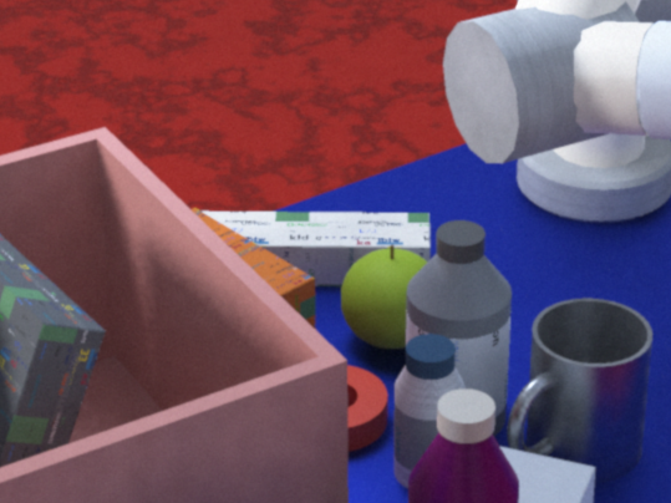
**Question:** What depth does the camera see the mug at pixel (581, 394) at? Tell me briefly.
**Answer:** Depth: 1.24 m.

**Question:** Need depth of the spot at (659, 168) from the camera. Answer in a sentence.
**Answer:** Its depth is about 1.54 m.

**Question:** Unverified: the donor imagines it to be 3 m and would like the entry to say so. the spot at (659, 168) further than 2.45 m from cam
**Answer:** nope

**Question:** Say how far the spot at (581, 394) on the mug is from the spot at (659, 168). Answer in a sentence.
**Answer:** That's roughly 0.34 m.

